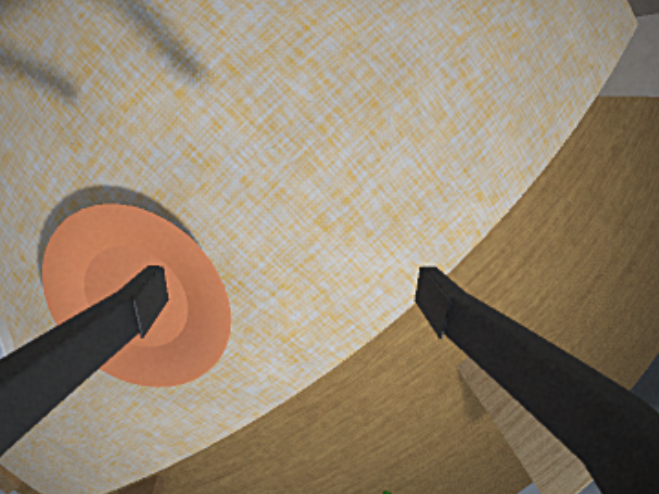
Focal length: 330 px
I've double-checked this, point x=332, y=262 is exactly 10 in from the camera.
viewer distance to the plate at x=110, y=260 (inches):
8.6
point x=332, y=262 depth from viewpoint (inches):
10
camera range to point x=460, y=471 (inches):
79.7
